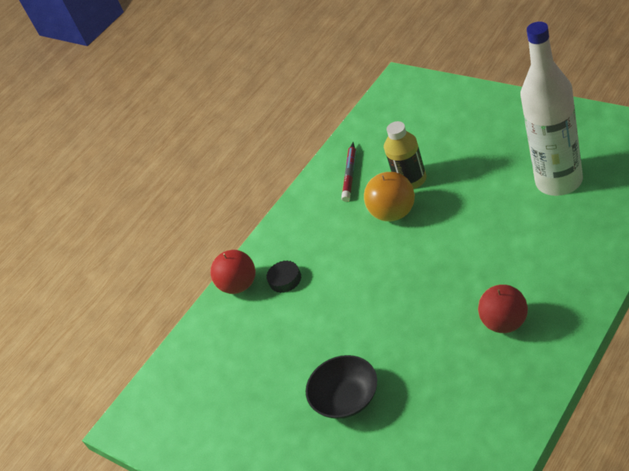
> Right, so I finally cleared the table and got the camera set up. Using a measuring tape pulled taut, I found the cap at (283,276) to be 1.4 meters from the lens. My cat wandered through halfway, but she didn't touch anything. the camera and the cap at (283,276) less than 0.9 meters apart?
Nope.
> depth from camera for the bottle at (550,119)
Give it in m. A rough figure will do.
1.3
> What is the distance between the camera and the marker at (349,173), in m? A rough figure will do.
1.5
